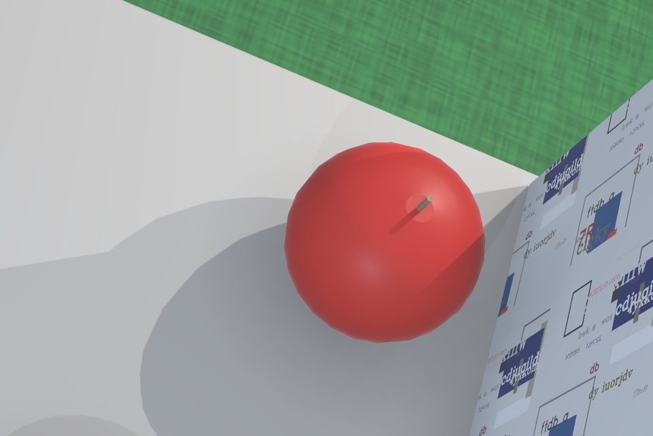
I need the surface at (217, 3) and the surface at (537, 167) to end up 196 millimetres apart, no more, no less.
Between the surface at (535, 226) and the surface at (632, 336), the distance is 151 millimetres.
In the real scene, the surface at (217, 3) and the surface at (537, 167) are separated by 362 millimetres, point to point.
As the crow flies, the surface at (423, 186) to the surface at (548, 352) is 83 millimetres.
